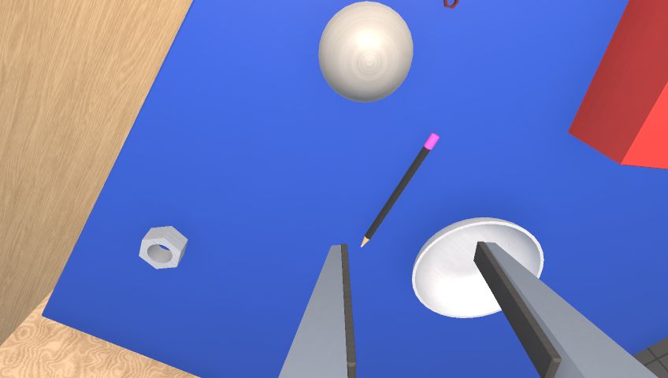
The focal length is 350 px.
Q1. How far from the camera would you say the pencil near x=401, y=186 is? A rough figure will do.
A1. That's 33 cm.

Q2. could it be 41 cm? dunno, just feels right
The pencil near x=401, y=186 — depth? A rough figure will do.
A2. 33 cm from the camera.

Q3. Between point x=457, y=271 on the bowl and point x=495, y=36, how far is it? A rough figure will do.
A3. I get 24 cm.

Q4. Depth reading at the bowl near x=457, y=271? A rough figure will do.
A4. Estimated at 39 cm.

